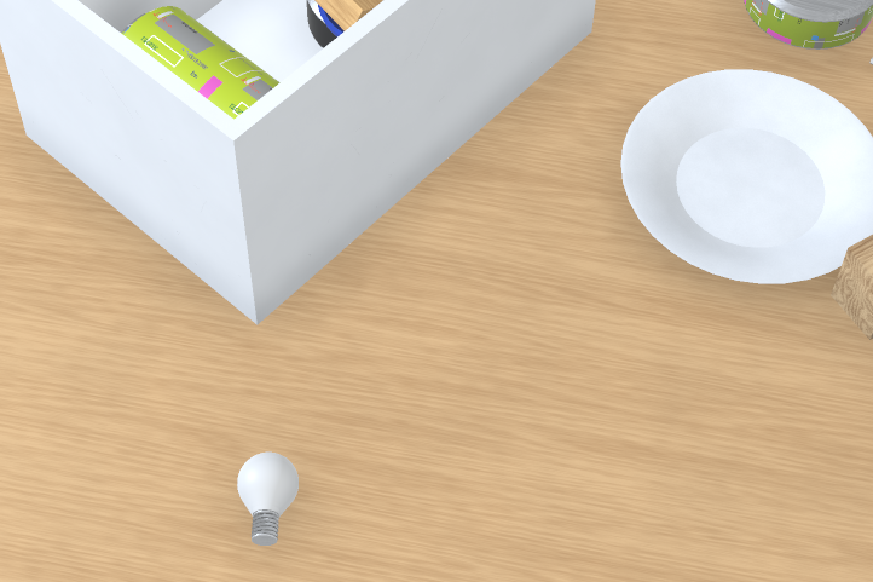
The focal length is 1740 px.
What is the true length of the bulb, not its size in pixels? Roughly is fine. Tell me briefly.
About 0.05 m, I think.
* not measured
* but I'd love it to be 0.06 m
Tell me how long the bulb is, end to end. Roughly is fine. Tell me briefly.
0.05 m end to end.
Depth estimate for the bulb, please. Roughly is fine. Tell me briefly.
I'd estimate 0.89 m.
